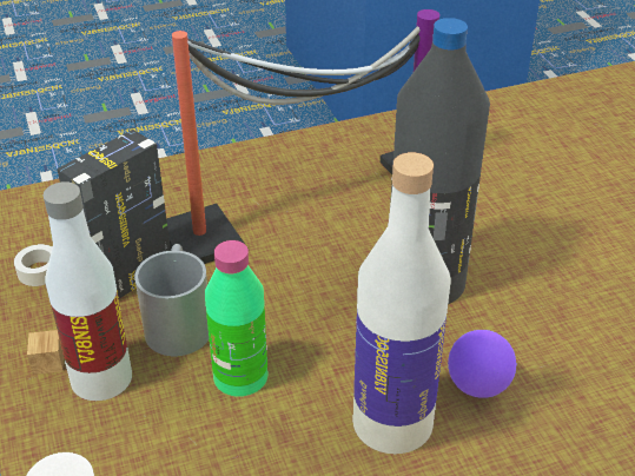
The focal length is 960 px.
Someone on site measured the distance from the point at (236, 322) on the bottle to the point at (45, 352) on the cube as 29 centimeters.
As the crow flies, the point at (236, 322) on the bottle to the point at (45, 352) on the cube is 29 centimeters.
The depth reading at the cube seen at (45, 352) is 131.7 centimeters.
